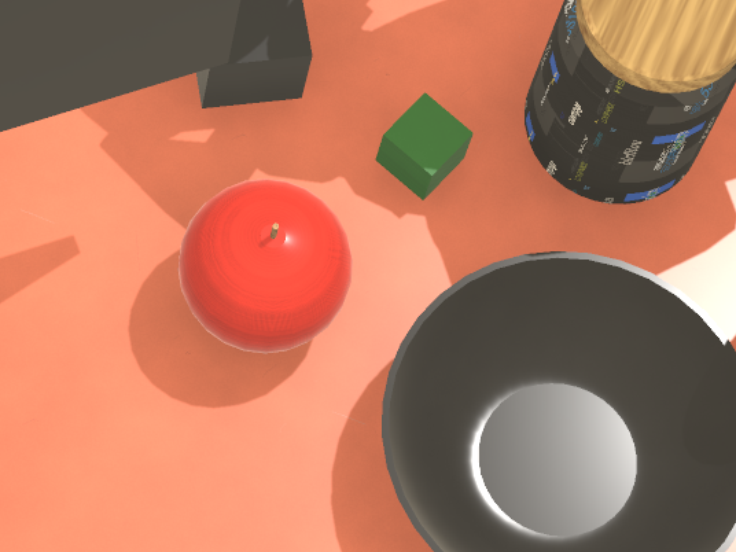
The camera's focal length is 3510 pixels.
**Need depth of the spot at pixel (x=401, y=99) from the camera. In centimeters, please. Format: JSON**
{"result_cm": 150}

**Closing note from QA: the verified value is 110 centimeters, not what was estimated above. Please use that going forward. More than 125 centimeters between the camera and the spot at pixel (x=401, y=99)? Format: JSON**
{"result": false}

